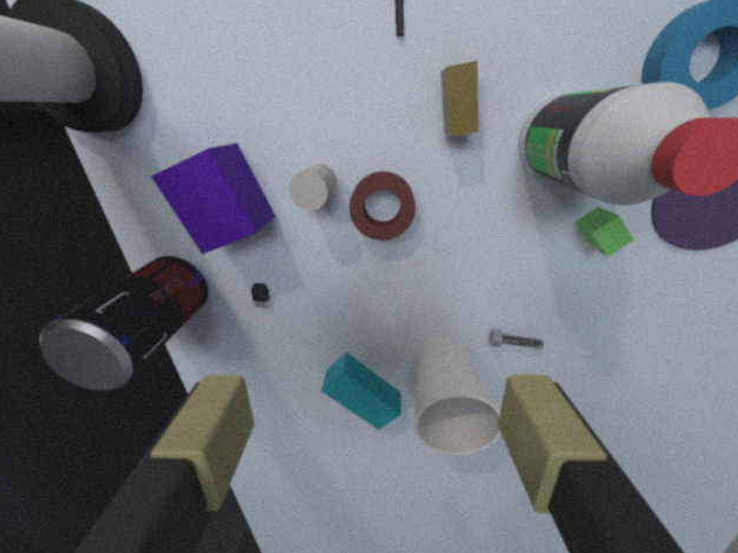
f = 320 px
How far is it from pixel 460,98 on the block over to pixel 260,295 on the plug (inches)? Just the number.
9.8
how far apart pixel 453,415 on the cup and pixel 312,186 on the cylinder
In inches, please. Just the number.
10.1
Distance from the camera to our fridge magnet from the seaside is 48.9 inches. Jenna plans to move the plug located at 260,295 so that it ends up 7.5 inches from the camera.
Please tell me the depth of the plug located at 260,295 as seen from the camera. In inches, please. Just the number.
13
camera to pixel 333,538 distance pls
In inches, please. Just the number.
21.8
